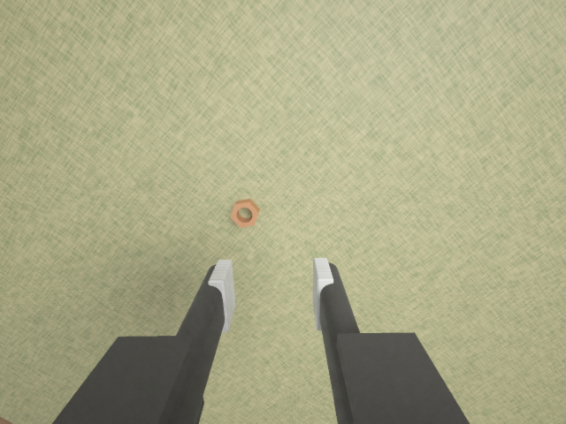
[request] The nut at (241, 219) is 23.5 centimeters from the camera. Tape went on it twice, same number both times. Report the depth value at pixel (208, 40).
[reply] About 19.8 centimeters.
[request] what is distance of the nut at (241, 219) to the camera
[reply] 23.5 centimeters.
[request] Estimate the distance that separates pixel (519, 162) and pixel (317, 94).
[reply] About 17 centimeters.
